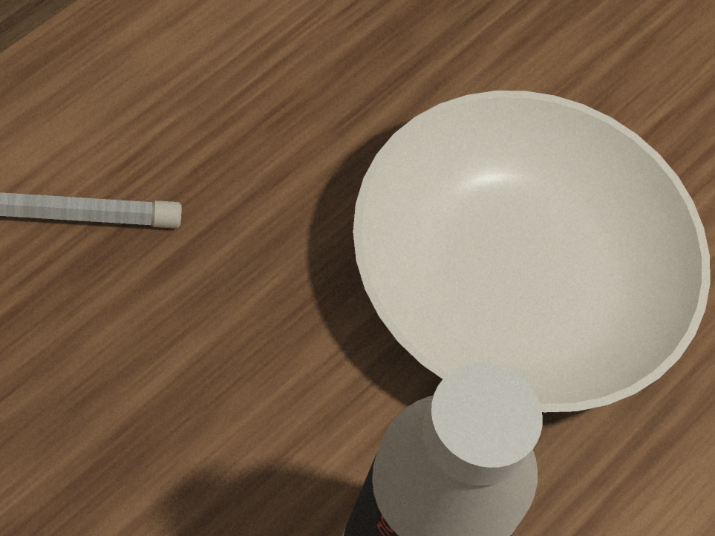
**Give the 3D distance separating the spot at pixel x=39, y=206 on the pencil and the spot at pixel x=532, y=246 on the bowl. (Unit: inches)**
6.8 inches.

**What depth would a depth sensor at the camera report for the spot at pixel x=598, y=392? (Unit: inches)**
23.7 inches.

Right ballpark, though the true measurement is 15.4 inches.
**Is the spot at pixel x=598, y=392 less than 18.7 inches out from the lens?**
Yes.

